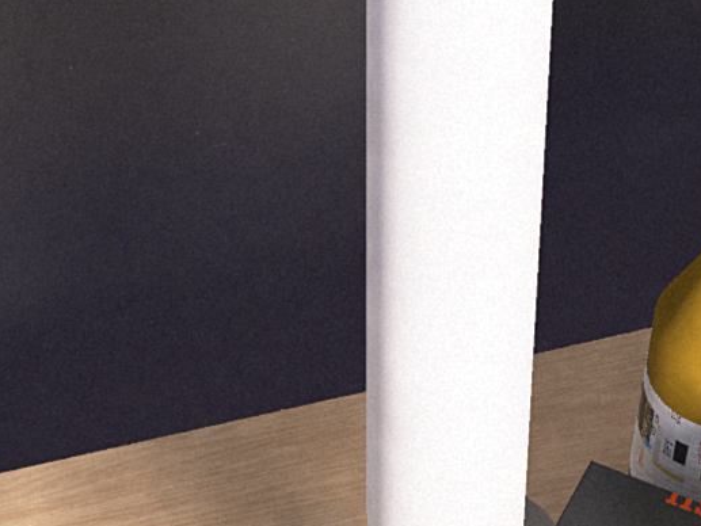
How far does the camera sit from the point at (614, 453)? about 5.8 feet
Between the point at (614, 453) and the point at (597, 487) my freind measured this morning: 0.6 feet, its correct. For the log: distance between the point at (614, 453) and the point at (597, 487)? 0.6 feet
